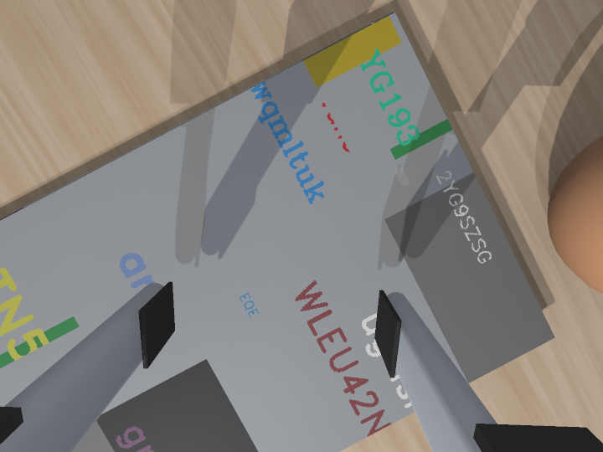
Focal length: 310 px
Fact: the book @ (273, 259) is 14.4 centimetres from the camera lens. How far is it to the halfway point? Going by the figure you gave, it's 7.2 centimetres.
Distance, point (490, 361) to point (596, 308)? 6.7 centimetres
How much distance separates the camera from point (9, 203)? Depth: 15.1 centimetres.
